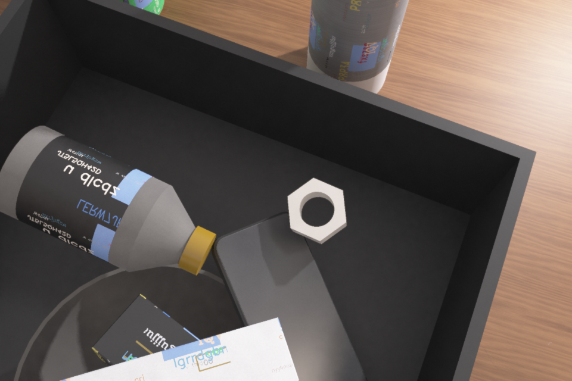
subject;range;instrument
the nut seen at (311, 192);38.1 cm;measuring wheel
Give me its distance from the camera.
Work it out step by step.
Distance ~ 38.1 cm (your figure)
There's nothing to calculate: the depth is 38.1 cm.
